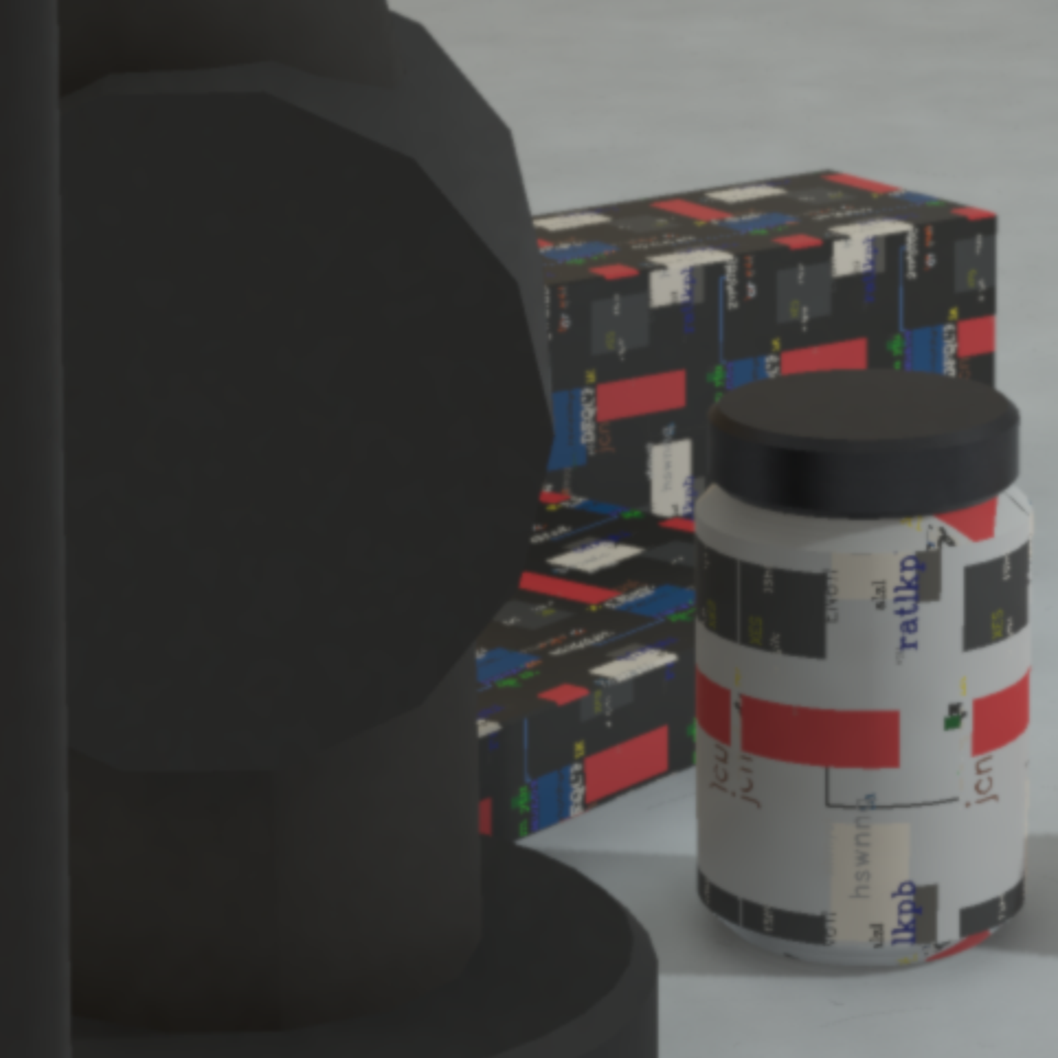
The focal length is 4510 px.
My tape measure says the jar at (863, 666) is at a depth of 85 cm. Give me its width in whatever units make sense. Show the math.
Depth ≈ 85.0 cm (from the question)
Edge pixels: (696, 667), (1028, 667)
Size in pixels = 1028 - 696 = 332 px
Physical size = depth · size in pixels / focal length = 85.0 · 332 / 4510 = 6.3 cm
